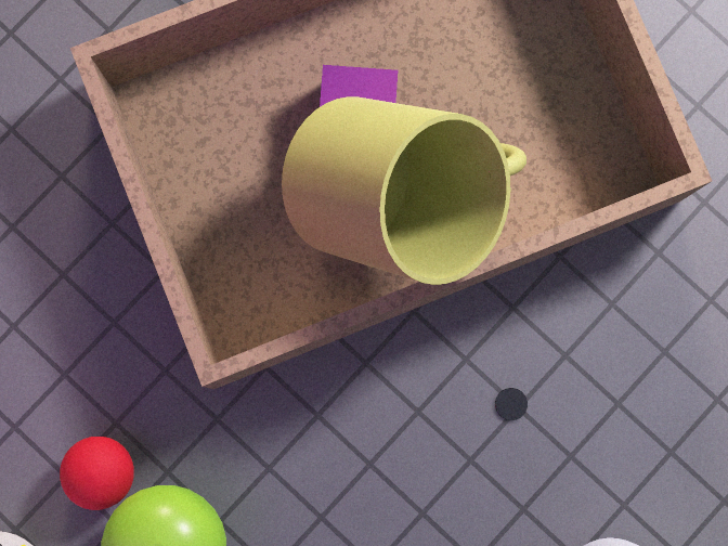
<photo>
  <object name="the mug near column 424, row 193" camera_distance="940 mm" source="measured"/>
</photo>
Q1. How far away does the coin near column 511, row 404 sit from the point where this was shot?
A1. The depth is 981 mm.

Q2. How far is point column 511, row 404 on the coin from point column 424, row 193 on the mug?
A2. Straight line: 161 mm.

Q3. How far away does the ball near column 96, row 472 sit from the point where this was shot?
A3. 926 mm.

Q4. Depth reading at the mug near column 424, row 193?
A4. The stated value is 940 mm.

